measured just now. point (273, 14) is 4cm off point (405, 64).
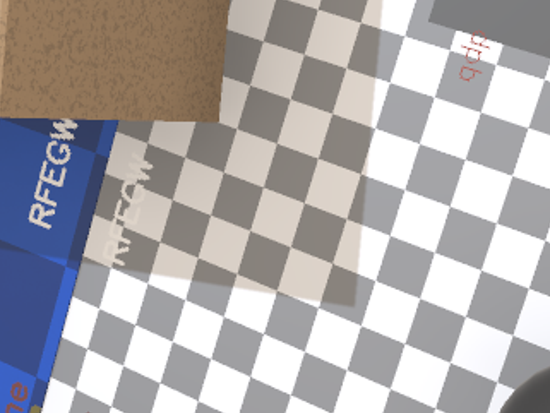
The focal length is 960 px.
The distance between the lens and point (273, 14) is 26cm.
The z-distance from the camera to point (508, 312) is 24cm.
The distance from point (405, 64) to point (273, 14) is 4cm.
